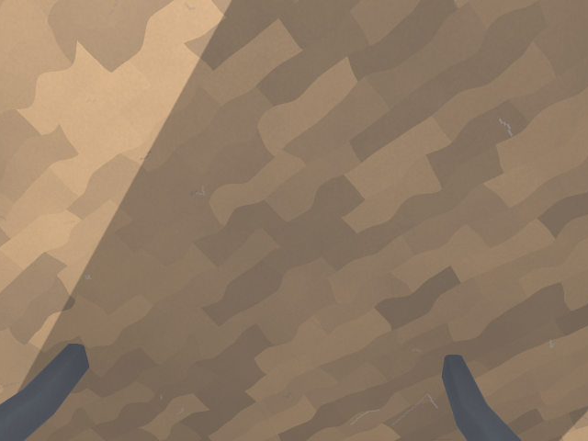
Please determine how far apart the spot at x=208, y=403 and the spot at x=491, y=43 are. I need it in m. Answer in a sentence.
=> Measured in 3D, the distance from the spot at x=208, y=403 to the spot at x=491, y=43 is 0.145 m.
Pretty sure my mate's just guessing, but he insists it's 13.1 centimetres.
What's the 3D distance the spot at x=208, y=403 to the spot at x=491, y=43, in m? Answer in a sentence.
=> In the real scene, the spot at x=208, y=403 and the spot at x=491, y=43 are separated by 0.145 m, point to point.
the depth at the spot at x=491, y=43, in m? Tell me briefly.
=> The depth at the spot at x=491, y=43 is 0.103 m.
